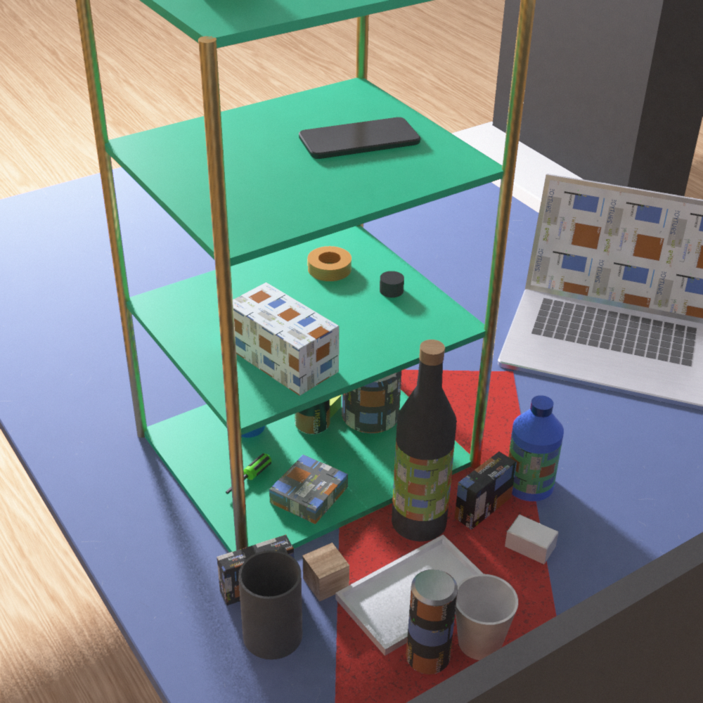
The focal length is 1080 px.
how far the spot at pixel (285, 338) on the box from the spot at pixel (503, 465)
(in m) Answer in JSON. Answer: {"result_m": 0.38}
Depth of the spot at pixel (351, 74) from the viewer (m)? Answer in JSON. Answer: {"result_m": 4.5}
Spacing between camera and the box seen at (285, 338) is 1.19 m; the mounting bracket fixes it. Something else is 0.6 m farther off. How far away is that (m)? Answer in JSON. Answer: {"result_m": 1.79}
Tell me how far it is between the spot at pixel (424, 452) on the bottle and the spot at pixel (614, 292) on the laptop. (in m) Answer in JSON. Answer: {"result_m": 0.63}
